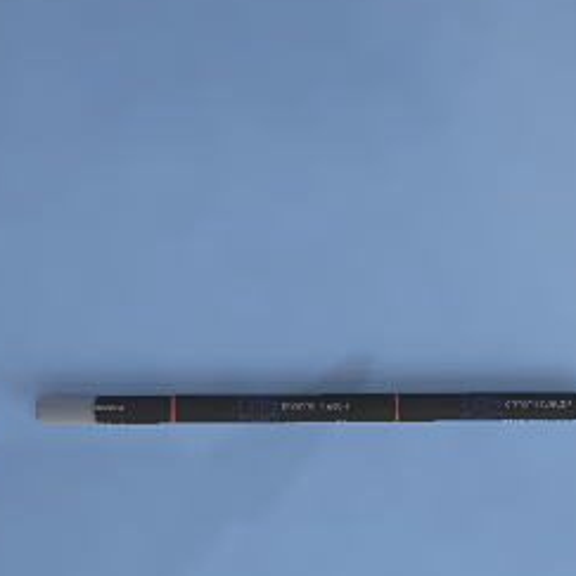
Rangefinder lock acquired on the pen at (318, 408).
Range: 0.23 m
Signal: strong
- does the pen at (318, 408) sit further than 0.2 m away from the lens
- Yep.
